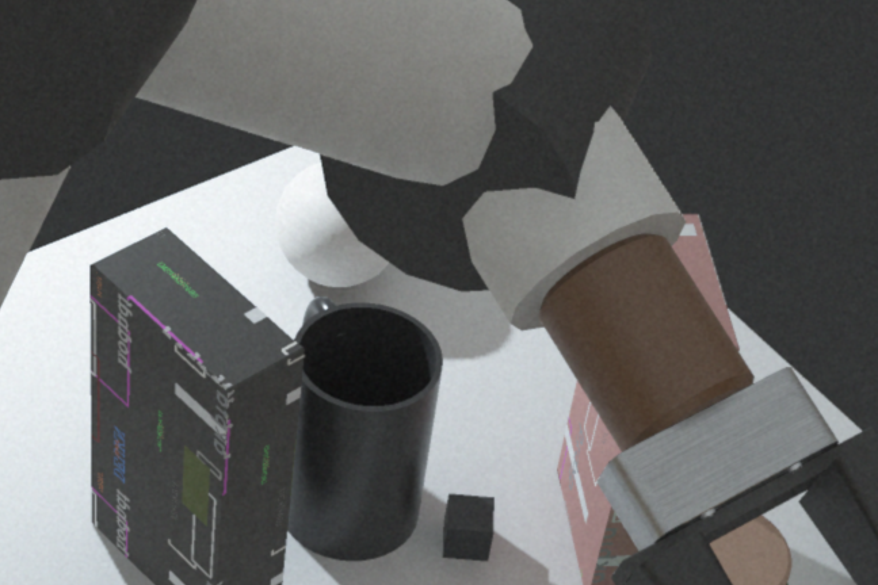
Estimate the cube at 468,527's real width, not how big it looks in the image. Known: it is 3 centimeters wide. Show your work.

Physical size = 3.0 cm (your figure)
So the width is 3.0 cm.
